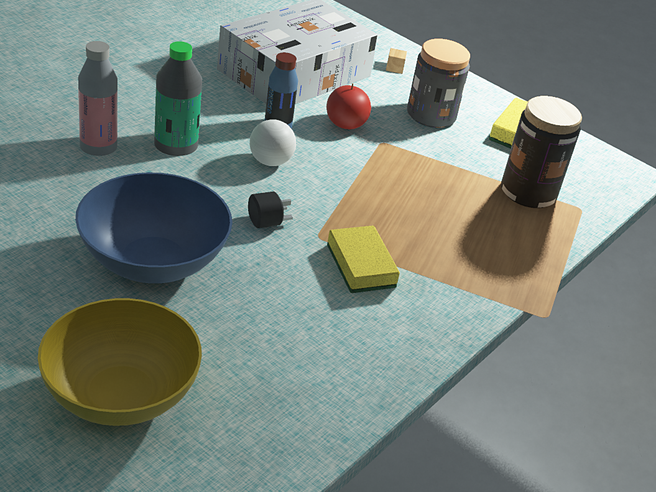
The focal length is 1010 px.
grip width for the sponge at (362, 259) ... 0.07m
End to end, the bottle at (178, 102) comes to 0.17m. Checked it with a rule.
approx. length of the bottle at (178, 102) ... 0.17m
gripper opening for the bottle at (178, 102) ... 0.06m
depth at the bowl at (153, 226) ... 1.34m
